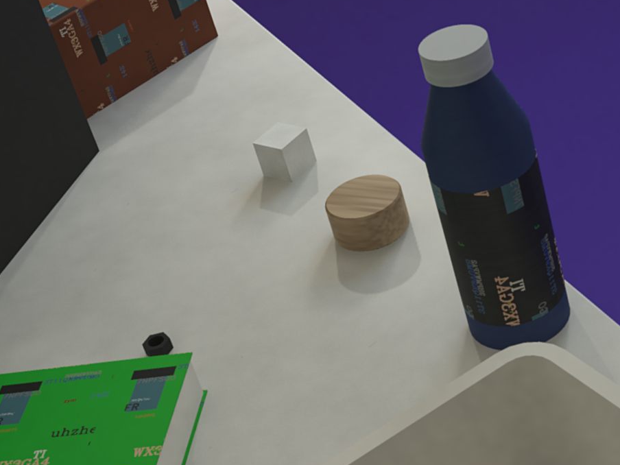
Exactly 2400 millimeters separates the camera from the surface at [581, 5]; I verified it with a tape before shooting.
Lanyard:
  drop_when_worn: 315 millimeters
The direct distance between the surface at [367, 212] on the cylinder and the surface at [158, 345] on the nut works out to 133 millimeters.
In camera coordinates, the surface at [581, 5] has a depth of 2400 millimeters.
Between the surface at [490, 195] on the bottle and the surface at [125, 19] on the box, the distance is 444 millimeters.
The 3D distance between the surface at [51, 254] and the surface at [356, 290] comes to 214 millimeters.
